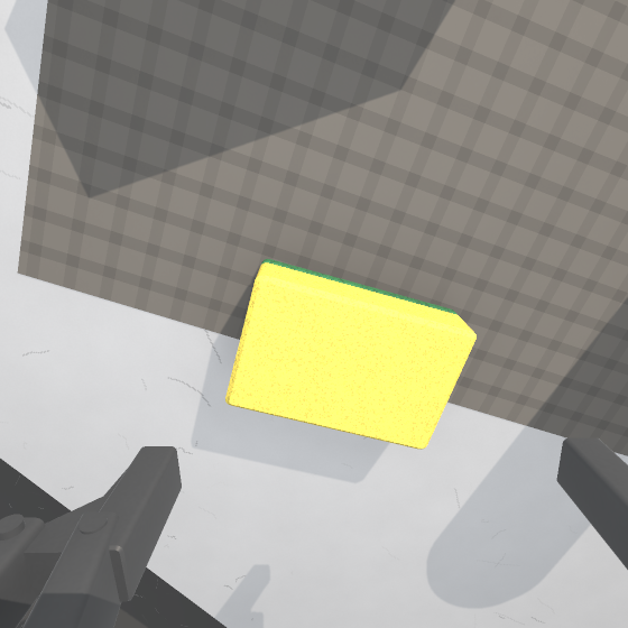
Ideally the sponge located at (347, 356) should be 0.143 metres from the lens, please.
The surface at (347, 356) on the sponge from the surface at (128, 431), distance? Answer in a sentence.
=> They're about 0.121 metres apart.
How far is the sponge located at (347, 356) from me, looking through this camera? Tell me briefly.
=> About 0.17 metres.
